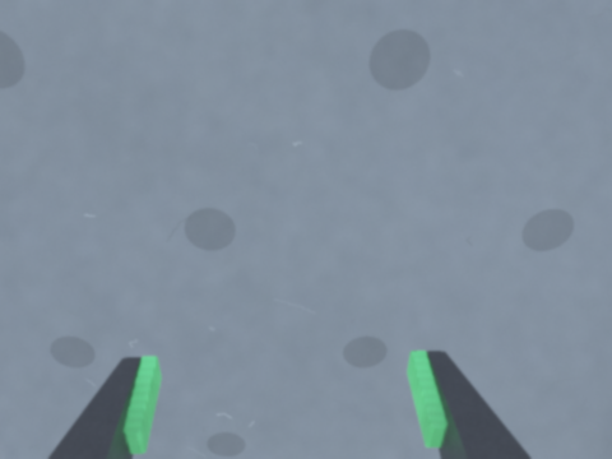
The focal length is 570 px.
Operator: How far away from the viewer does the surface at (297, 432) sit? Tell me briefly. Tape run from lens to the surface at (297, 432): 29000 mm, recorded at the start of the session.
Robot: About 146 mm, going by the photo. Is 29000 mm a typo?
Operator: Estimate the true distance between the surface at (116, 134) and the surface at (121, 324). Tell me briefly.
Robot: Roughly 46 mm in a straight line.
